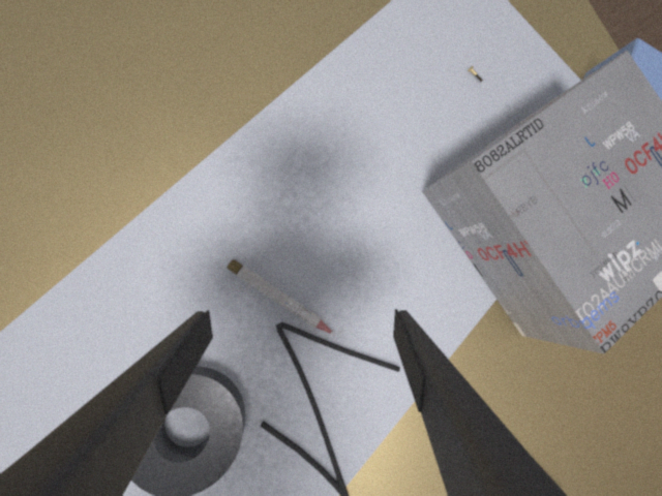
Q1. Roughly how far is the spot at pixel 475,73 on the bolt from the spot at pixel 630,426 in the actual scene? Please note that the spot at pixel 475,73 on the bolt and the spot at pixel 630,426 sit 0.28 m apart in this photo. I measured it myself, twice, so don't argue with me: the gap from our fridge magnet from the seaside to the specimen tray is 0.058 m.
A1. 0.28 m

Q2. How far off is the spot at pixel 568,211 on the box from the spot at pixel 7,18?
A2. 0.34 m

